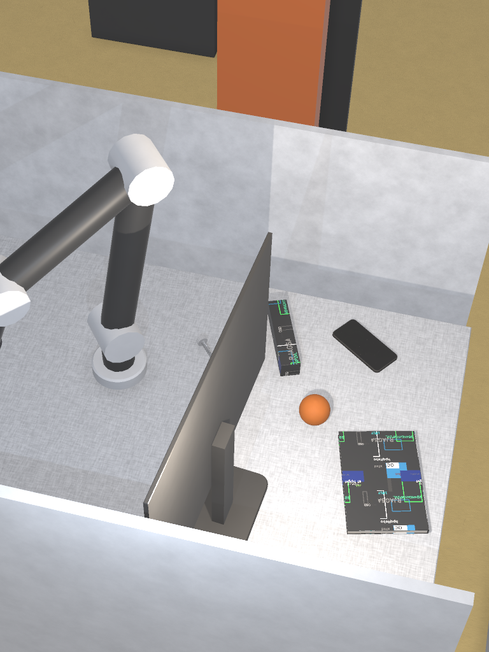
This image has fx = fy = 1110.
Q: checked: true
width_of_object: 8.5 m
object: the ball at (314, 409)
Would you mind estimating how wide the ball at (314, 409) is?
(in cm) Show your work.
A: 8.5 m can't be right, so I'll go by the picture.
Distance from the camera ≈ 233.2 cm
Edges: (299, 410), (330, 410)
Size in pixels = 330 - 299 = 31 px
Real size = distance from the camera * size in pixels / focal length = 233.2 * 31 / 1110 = 6.5 cm
